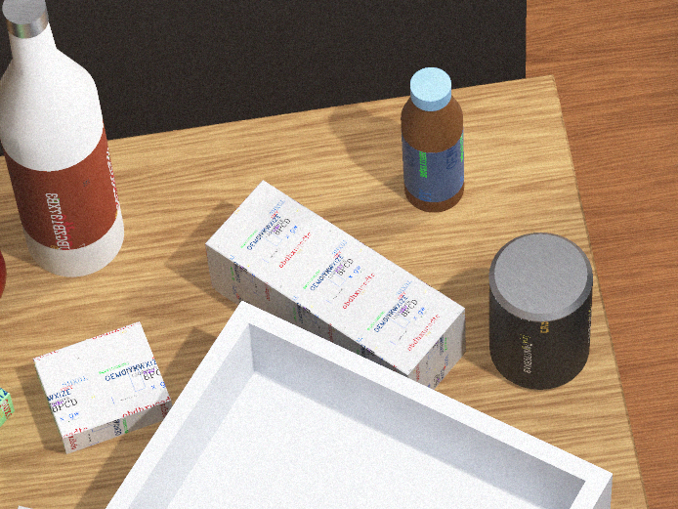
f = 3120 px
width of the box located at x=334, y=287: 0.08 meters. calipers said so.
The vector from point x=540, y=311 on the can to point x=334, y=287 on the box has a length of 0.17 meters.
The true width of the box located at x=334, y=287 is 0.08 meters.
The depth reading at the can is 2.31 meters.
